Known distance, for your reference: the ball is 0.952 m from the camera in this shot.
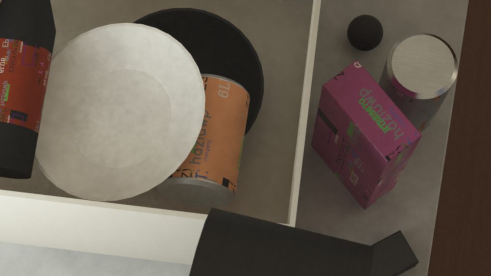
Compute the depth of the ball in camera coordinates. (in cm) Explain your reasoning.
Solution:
Distance = 95.2 cm (from the question)
There's nothing to calculate: the depth is 95.2 cm.
